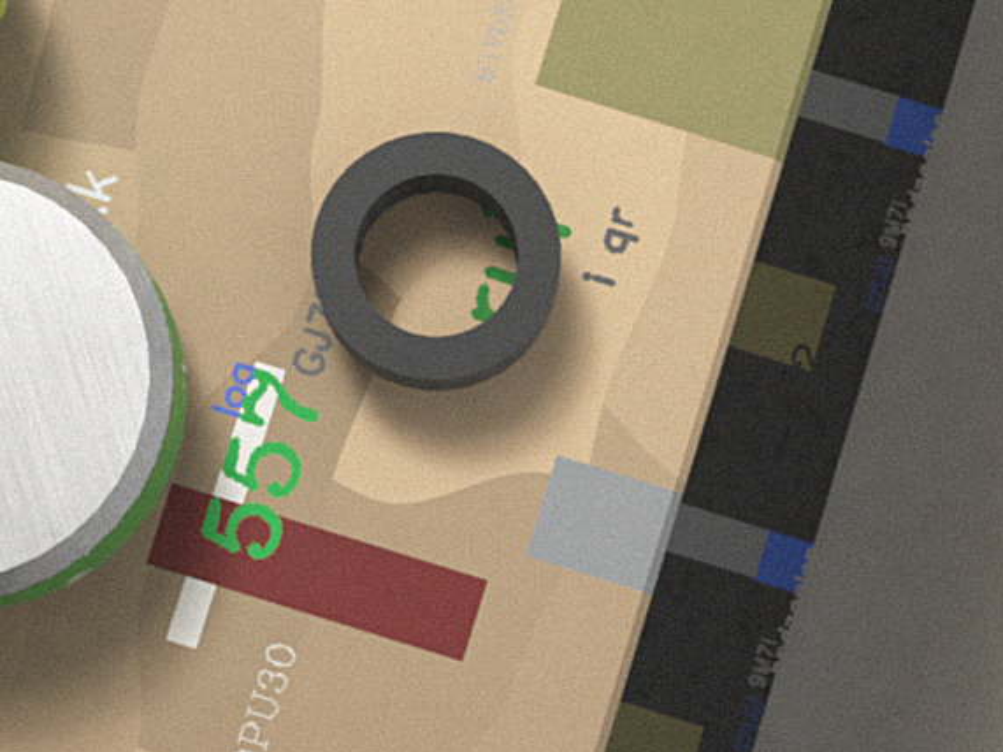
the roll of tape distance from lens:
53.7 centimetres
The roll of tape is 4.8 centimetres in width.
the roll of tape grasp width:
4.8 centimetres
